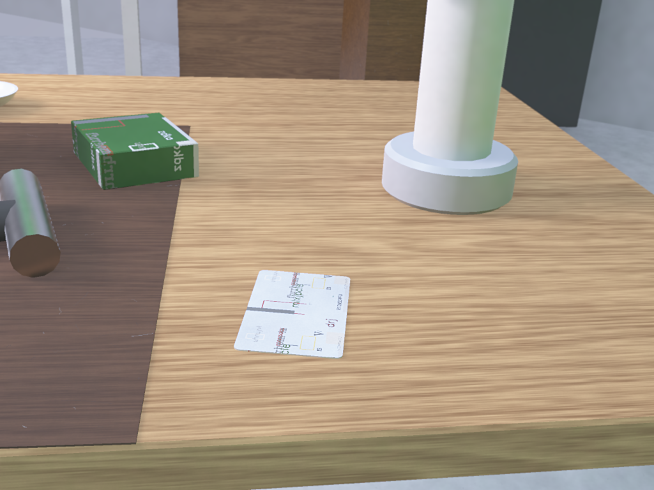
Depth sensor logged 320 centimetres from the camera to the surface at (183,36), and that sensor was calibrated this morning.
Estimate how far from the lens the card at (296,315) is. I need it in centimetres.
The camera is 34.8 centimetres from the card at (296,315).
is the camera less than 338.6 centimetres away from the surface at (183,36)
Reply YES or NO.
YES
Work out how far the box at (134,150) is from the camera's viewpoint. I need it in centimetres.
Depth: 47.3 centimetres.
